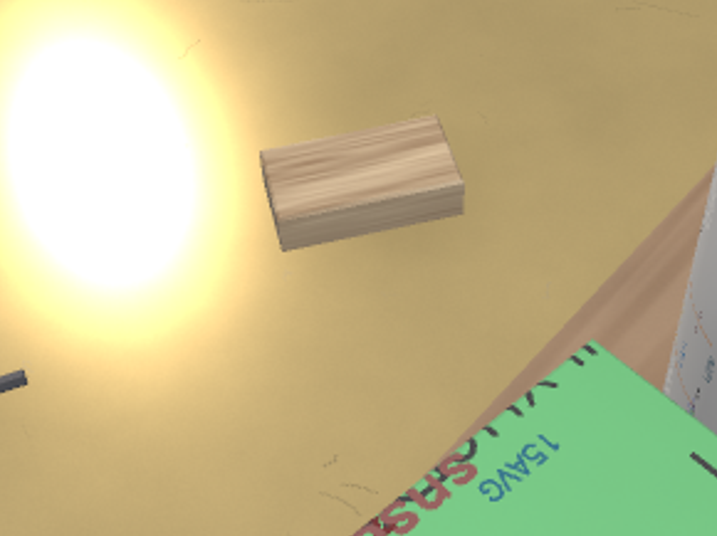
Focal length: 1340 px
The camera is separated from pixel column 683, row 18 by 40.1 cm.
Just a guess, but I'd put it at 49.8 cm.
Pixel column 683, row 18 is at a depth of 40.1 cm.
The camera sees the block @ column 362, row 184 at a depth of 34.6 cm.
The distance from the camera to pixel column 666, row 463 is 20 cm.
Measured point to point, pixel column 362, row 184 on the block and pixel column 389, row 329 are 4 cm apart.
